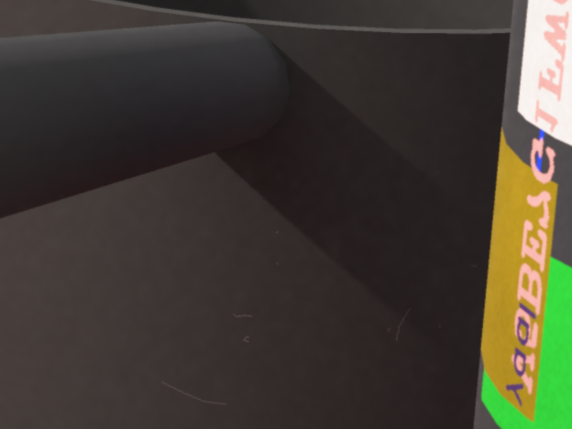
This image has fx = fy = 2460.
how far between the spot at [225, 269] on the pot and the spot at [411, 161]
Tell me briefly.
Just about 3.9cm.
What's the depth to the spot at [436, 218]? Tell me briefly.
Depth: 43.9cm.
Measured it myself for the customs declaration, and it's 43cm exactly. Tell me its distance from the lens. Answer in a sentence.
The depth is 43cm.
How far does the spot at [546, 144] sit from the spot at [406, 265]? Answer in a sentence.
I get 16cm.
